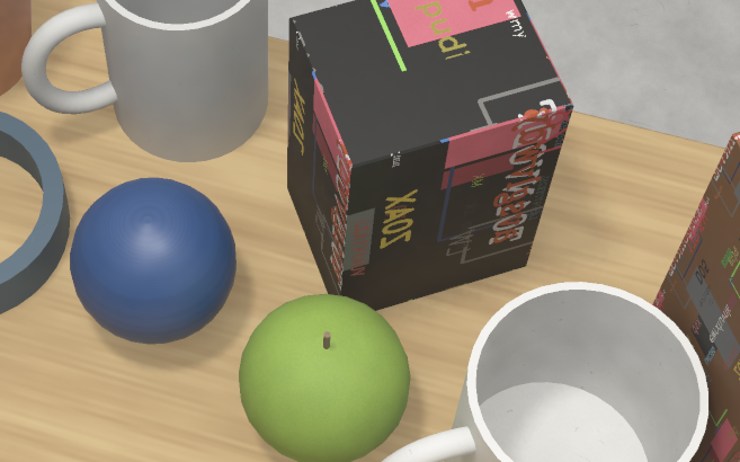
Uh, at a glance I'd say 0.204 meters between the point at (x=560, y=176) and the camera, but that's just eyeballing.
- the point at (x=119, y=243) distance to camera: 0.601 meters
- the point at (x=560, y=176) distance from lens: 0.7 meters
